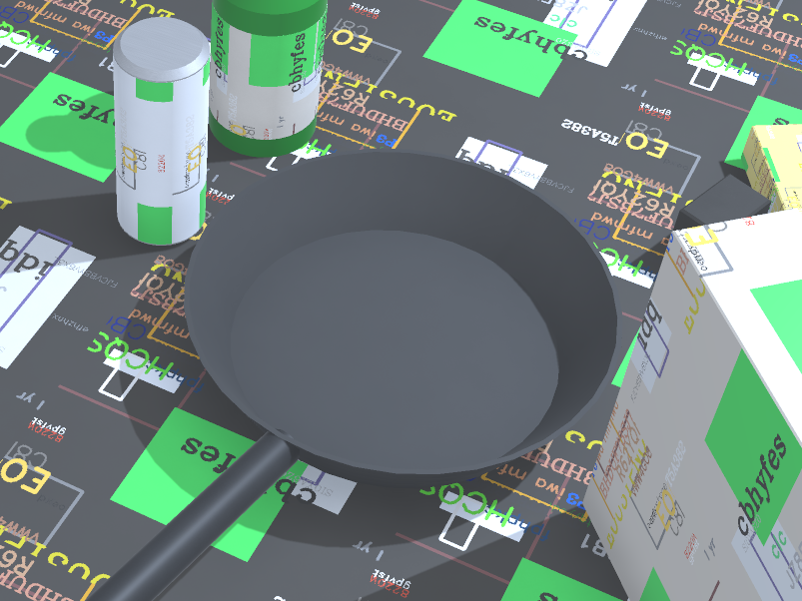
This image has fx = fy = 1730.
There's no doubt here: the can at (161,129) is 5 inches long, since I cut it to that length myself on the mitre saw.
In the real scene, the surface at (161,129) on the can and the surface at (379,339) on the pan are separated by 6.2 inches, point to point.
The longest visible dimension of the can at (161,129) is 5 inches.
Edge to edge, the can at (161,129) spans 1.9 inches.
